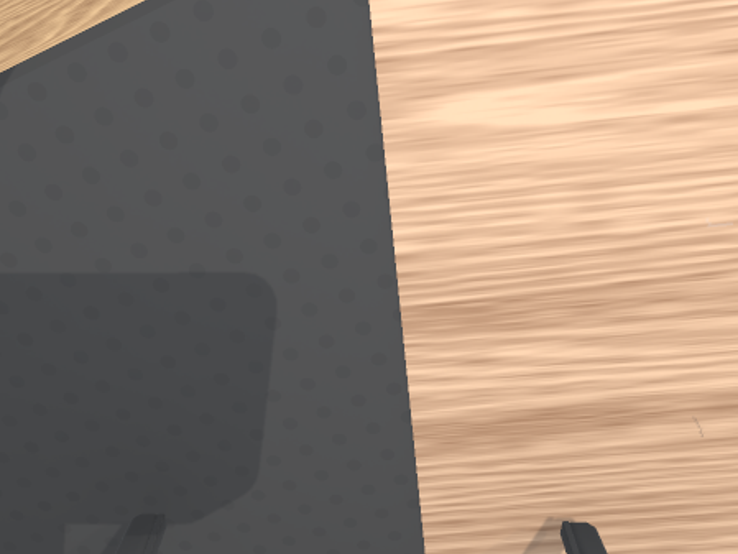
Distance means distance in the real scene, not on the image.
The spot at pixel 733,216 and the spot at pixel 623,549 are 9 cm apart.
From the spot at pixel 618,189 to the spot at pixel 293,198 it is 6 cm.
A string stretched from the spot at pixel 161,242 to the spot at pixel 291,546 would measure 8 cm.
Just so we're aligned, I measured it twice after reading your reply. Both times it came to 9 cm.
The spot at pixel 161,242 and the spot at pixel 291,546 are 9 cm apart.
